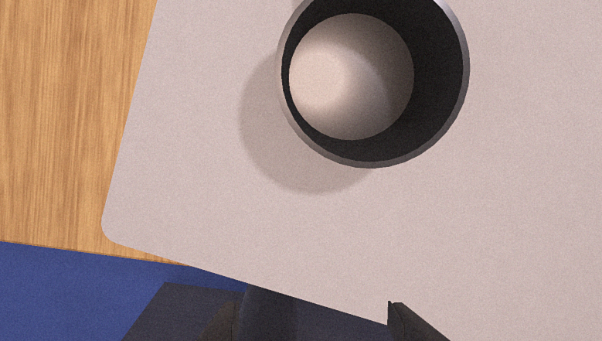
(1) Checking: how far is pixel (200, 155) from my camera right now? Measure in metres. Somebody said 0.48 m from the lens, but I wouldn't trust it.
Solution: Approx. 0.356 m.
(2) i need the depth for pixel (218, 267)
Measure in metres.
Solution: Approx. 0.367 m.
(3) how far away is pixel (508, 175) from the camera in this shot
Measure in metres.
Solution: Approx. 0.356 m.
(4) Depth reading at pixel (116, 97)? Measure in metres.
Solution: Approx. 0.352 m.
